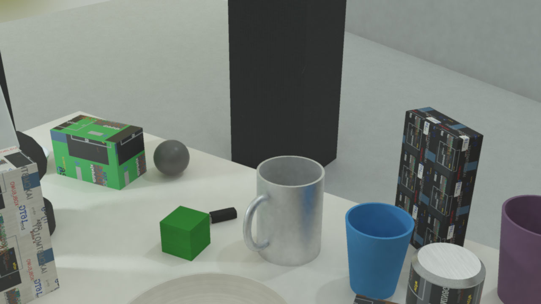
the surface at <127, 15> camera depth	543.6 centimeters
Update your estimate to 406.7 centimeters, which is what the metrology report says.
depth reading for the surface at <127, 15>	406.7 centimeters
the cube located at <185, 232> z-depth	53 centimeters
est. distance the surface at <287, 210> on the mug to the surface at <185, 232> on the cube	9.7 centimeters
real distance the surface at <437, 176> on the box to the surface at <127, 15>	385.7 centimeters
